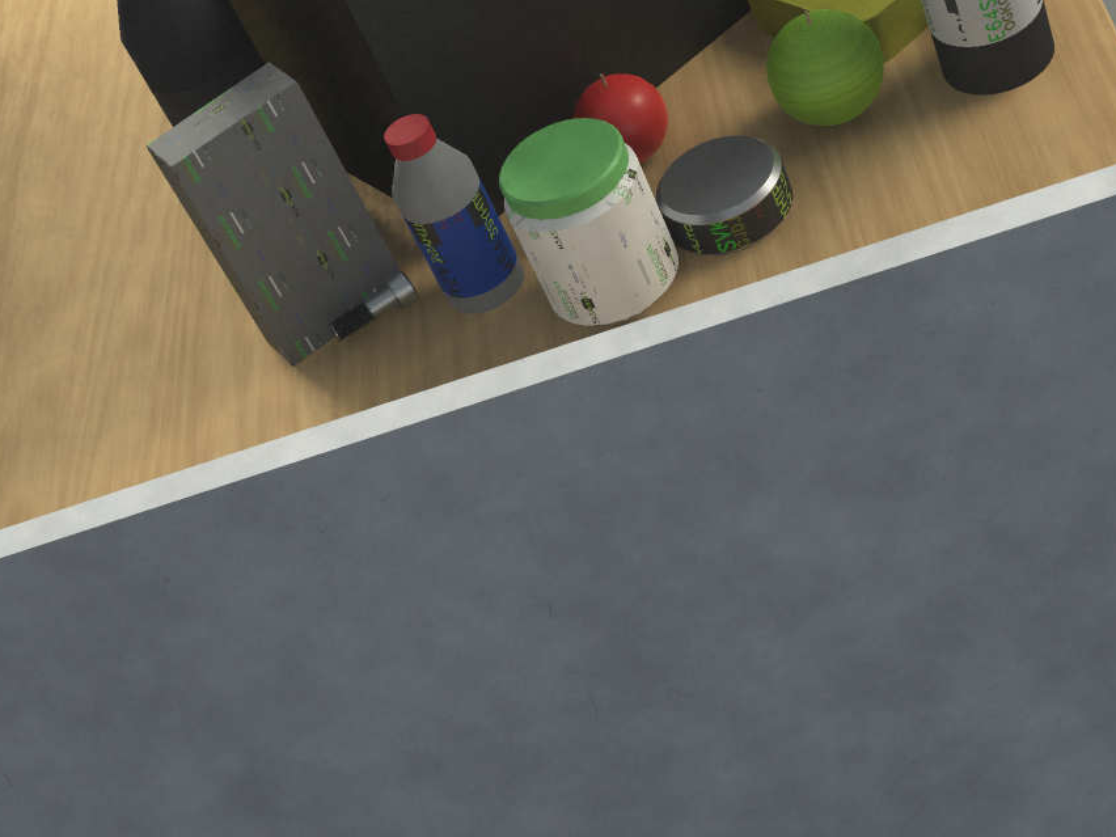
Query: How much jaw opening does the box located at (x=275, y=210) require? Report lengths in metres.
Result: 0.1 m.
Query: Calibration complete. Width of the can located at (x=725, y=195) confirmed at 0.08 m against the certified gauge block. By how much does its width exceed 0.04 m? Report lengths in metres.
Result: 0.04 m.
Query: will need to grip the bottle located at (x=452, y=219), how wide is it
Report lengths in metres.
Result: 0.05 m.
